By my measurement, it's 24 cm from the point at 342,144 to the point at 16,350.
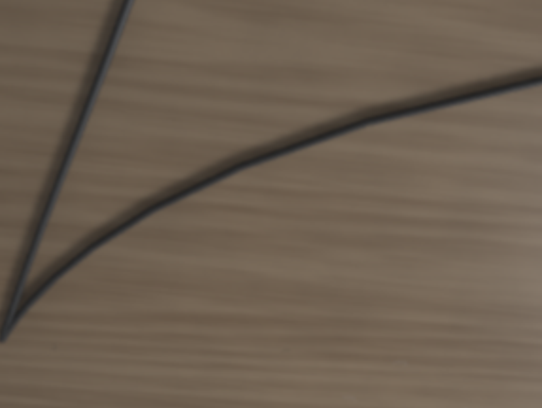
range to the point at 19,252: 41 cm
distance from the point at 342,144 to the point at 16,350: 24 cm
